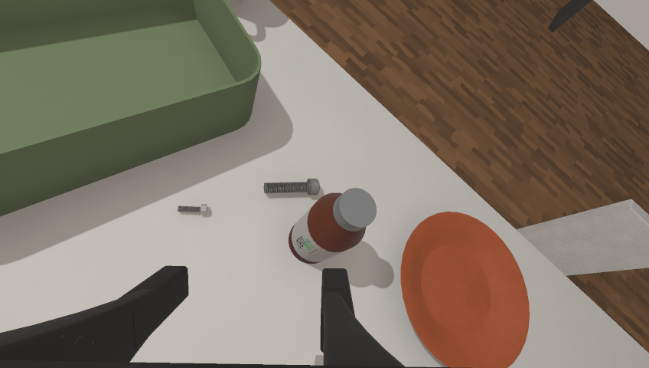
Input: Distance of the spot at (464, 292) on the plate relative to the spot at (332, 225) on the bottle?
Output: 0.23 metres
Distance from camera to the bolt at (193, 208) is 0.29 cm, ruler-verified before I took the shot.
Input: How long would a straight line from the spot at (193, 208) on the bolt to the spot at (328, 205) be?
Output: 0.14 metres
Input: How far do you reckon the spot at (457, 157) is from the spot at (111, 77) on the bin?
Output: 1.69 metres
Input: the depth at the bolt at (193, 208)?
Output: That 0.29 cm doesn't fit this picture. I'd estimate 0.29 metres.
